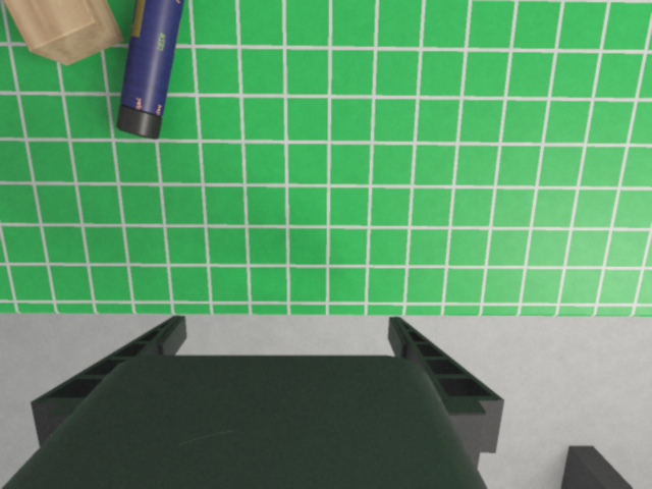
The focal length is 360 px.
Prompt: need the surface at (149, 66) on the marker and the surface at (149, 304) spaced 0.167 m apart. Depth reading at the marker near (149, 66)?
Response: approx. 0.158 m

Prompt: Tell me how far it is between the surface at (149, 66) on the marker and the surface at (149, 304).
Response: approx. 0.123 m

